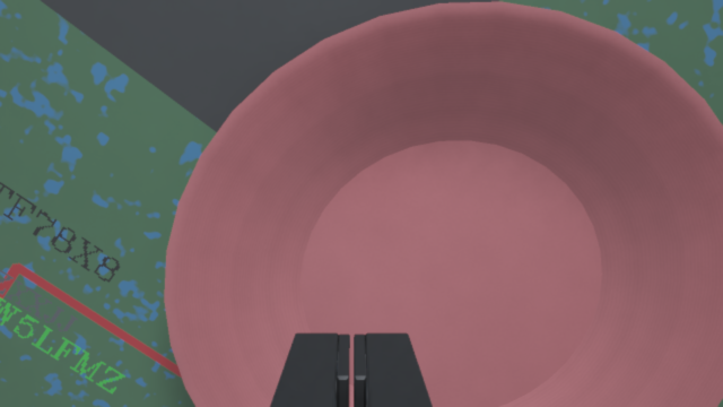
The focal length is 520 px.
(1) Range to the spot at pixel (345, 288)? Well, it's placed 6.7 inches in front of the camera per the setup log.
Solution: In camera coordinates, the spot at pixel (345, 288) has a depth of 6.7 inches.
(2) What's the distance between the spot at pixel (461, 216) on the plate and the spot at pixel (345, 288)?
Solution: Straight-line distance, the spot at pixel (461, 216) on the plate to the spot at pixel (345, 288): 1.7 inches.
